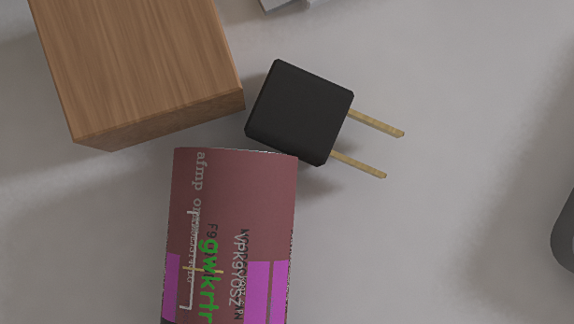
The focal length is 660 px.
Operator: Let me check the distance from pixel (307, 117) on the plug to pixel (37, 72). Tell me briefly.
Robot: Looks like 80 millimeters.
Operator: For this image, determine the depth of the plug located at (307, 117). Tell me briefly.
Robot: Estimated at 177 millimeters.
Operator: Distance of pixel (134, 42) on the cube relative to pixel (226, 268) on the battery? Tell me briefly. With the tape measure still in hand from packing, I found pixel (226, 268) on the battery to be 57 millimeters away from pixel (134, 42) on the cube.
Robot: It's 57 millimeters, as stated.
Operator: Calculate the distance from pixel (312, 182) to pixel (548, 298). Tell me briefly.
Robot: Straight line: 78 millimeters.
